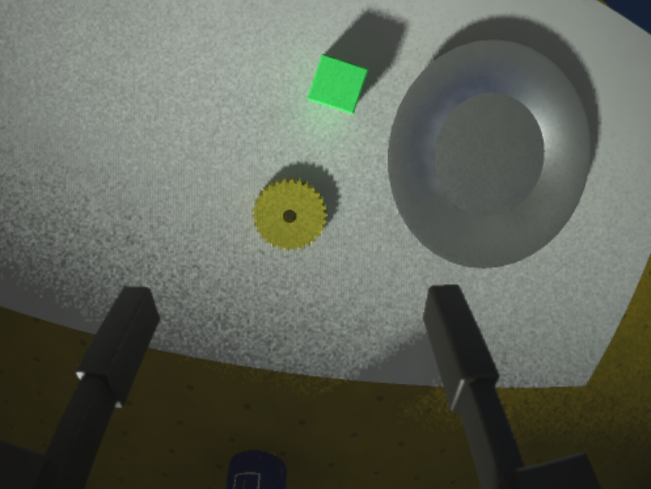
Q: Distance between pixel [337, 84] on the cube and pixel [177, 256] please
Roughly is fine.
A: about 15 centimeters
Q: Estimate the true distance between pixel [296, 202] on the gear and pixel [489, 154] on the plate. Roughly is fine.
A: about 12 centimeters
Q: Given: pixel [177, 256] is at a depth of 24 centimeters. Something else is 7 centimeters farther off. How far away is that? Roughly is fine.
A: 31 centimeters
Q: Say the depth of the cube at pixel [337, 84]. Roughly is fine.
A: about 18 centimeters
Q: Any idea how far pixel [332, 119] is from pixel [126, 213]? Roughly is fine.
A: about 14 centimeters
